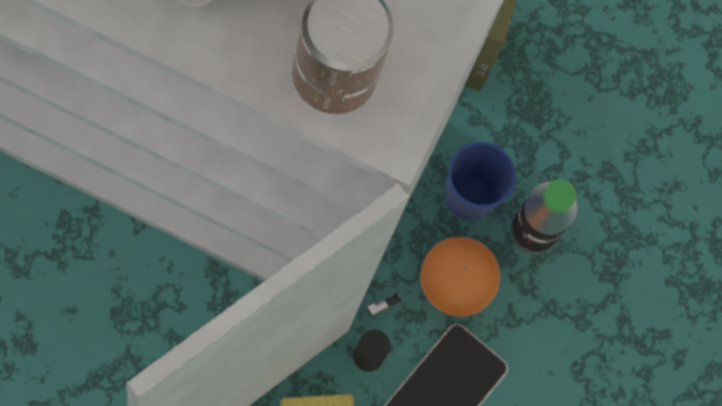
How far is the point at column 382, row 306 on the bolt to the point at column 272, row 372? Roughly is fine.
~0.2m

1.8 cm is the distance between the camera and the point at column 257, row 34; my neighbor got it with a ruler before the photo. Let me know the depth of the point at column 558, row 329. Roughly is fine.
Estimated at 2.3m.

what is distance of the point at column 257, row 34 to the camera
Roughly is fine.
About 1.8m, going by the photo. Is 1.8 cm a typo?

